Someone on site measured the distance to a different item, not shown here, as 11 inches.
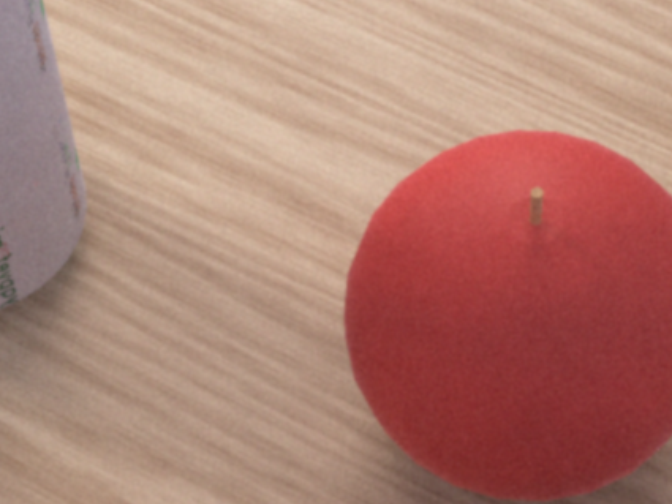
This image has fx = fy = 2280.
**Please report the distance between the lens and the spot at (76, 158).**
~21.3 inches

